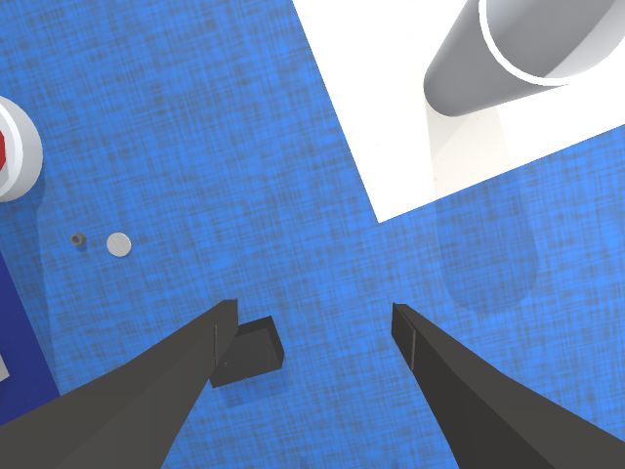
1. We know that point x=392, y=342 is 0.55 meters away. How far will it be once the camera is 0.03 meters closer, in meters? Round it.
That would be 0.52 meters.
